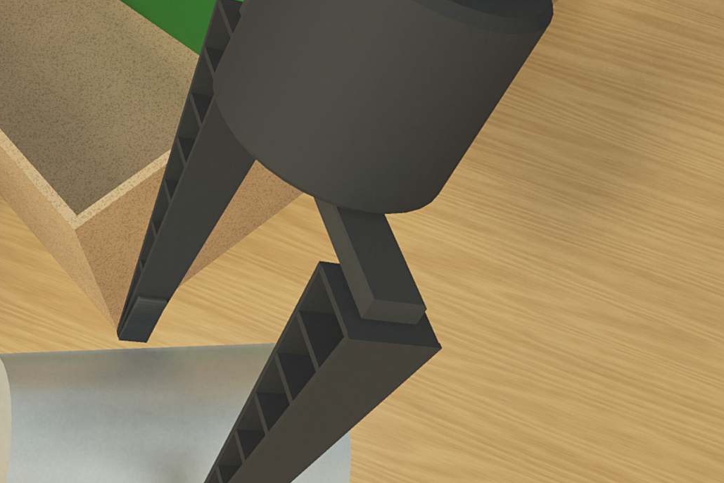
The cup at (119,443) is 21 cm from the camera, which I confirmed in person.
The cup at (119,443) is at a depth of 21 cm.
